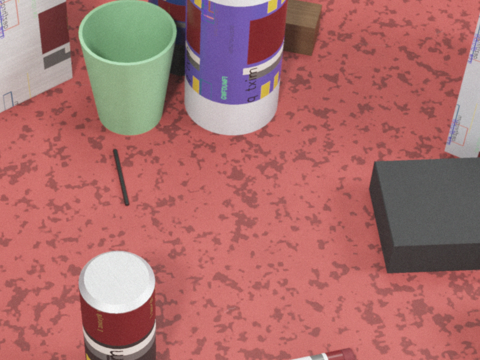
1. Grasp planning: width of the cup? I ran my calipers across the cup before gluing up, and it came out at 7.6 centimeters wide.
7.6 centimeters
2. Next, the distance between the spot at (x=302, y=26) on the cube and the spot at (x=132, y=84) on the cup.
Approx. 20.2 centimeters
